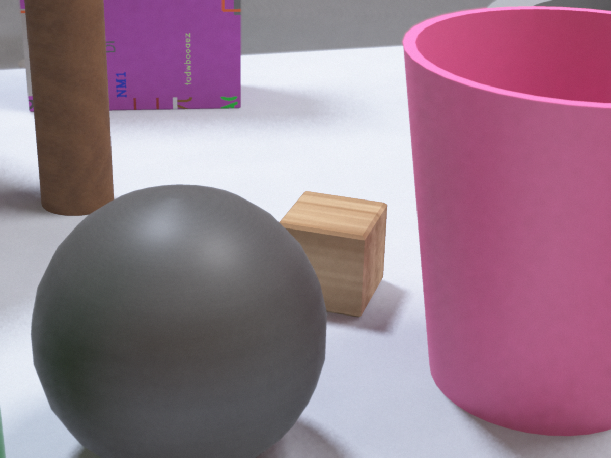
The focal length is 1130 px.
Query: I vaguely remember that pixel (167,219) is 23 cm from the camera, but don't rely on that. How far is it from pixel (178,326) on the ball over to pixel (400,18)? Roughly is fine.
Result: 292 cm
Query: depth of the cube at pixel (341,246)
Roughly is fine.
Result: 32 cm
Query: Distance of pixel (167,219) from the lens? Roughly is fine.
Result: 24 cm
